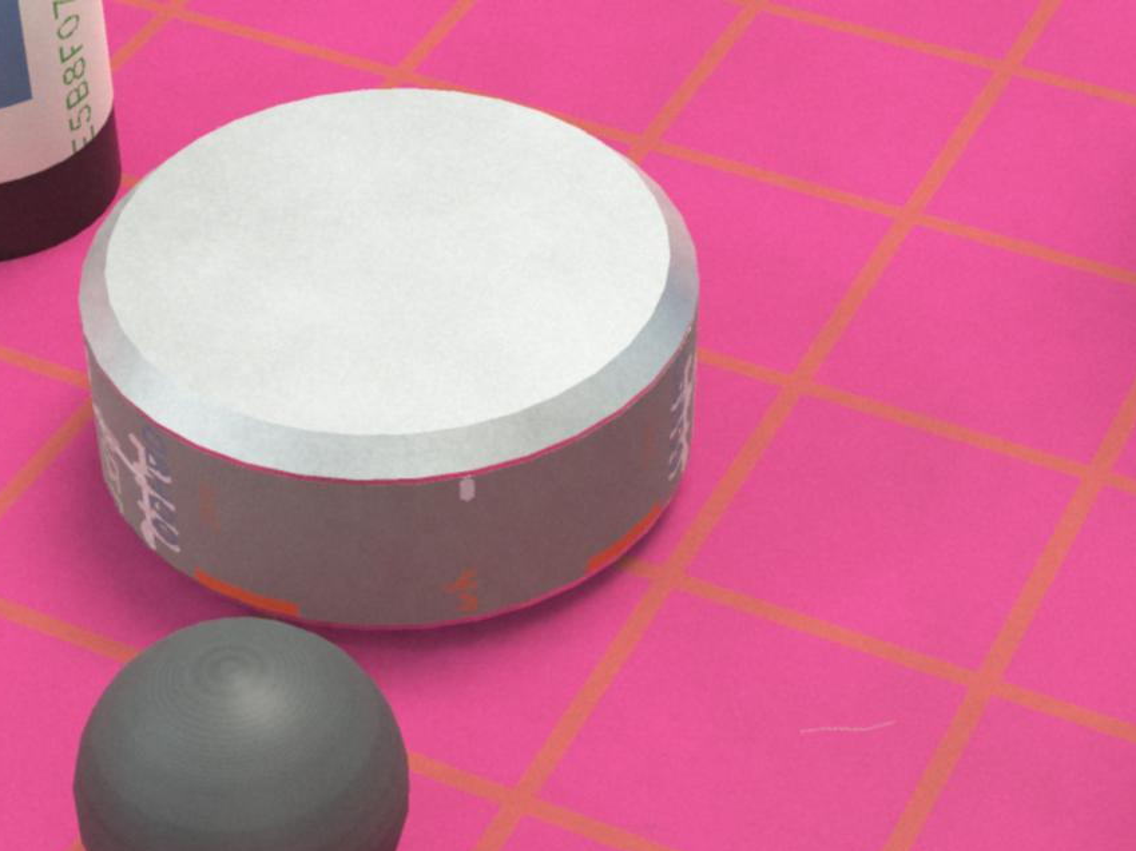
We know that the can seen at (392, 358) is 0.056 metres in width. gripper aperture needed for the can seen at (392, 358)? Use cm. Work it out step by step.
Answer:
Actual size ~ 5.6 cm (given)
Answer: 5.6 cm
